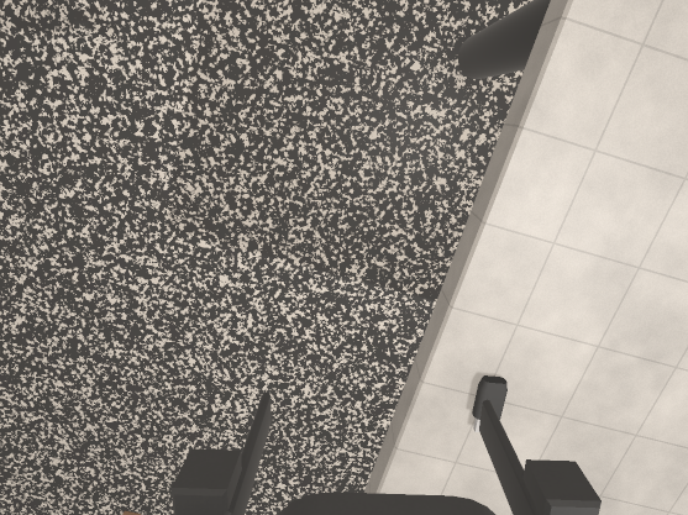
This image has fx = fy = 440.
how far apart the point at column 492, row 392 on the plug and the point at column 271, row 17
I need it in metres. 0.899
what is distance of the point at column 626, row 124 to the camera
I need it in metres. 0.239
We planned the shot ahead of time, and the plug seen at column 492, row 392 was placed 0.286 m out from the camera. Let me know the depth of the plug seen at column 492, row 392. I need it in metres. 0.286
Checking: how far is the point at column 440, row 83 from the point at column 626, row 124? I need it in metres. 0.781
